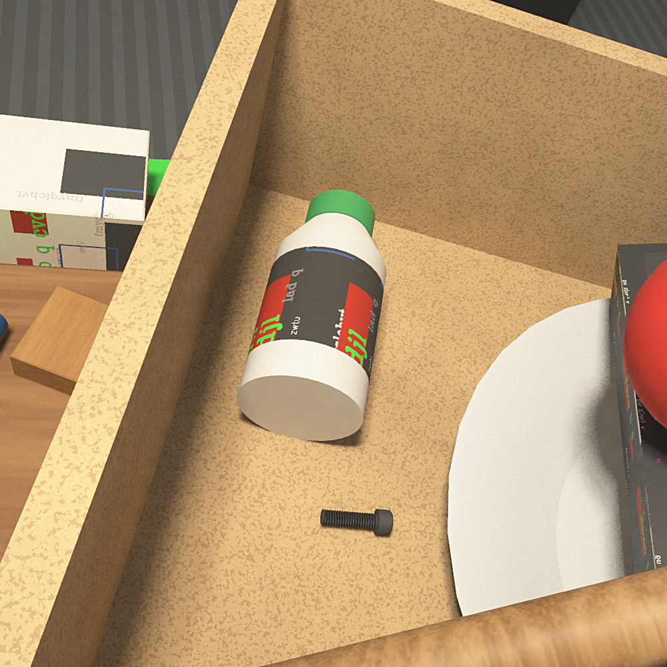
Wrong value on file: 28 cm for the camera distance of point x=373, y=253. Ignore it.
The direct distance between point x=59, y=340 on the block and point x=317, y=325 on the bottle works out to 9.8 cm.
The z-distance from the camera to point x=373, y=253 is 29.4 cm.
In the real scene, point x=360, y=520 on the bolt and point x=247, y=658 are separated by 6.1 cm, point to point.
